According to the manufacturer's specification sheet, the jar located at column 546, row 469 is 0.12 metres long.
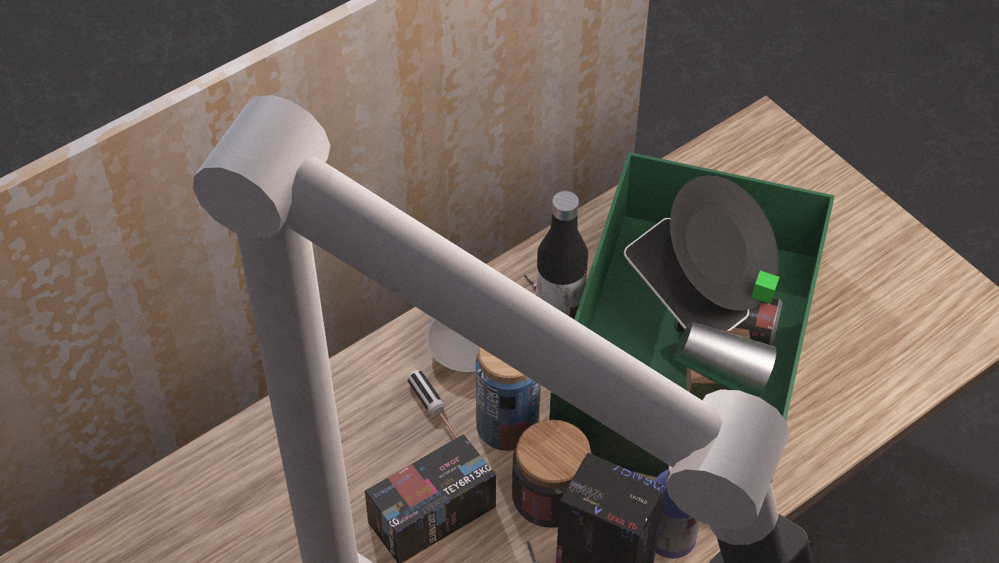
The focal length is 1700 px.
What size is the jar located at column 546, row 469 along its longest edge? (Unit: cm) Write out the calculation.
Physical span: about 12.0 cm, as given
There's nothing to calculate: the length is 12.0 cm.
